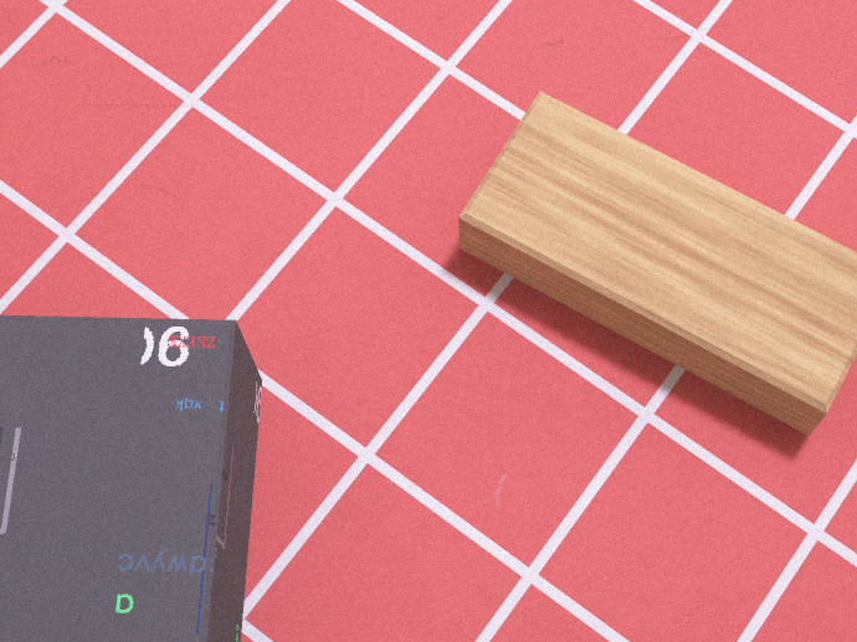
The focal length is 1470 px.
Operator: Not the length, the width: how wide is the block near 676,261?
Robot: 37 mm.
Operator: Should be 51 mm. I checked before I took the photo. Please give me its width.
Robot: 51 mm.
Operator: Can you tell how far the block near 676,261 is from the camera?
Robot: 408 mm.
